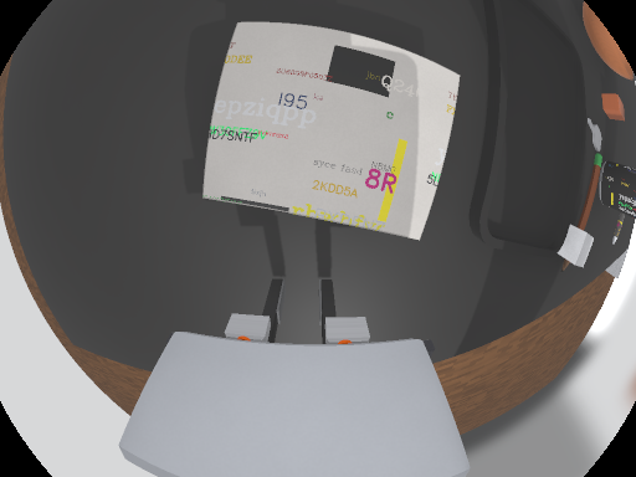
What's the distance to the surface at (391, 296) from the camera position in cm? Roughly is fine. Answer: 13
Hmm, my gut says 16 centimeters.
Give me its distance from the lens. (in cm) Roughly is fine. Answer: 13
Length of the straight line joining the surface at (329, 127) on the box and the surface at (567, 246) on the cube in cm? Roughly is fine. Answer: 22
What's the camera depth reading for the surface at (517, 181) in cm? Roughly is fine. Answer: 10
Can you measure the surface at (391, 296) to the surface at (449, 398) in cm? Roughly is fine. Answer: 226
